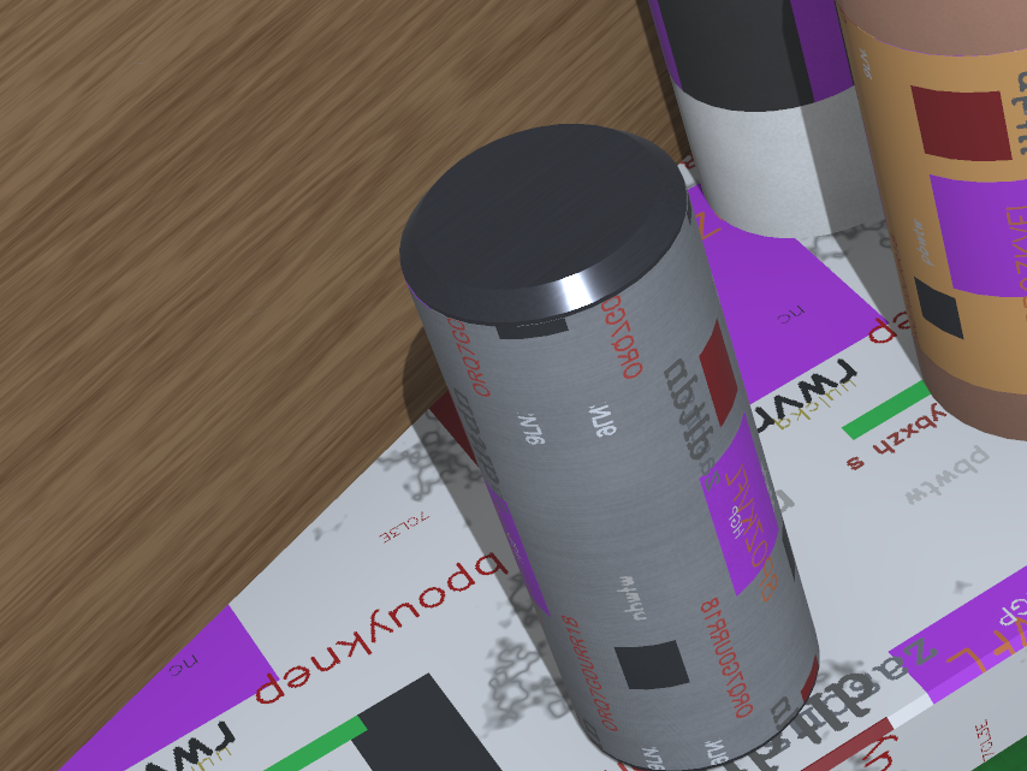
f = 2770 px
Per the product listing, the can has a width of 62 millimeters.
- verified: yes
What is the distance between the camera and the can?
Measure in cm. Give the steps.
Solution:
Actual span = 6.2 cm (as stated)
Edge pixels: (491, 498), (747, 399)
Span in the image = √((747 − 491)² + (498 − 399)²) = 274 px
Depth = focal length × actual span / span in the image = 2770 × 6.2 / 274 = 62.7 cm
